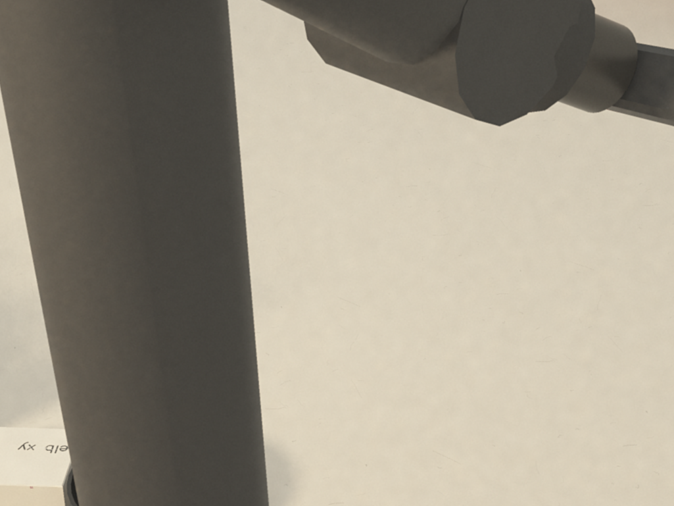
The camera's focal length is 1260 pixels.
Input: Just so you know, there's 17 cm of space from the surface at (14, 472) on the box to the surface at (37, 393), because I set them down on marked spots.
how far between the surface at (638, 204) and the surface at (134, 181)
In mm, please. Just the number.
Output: 1286
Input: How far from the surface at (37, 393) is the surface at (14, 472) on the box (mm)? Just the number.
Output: 170
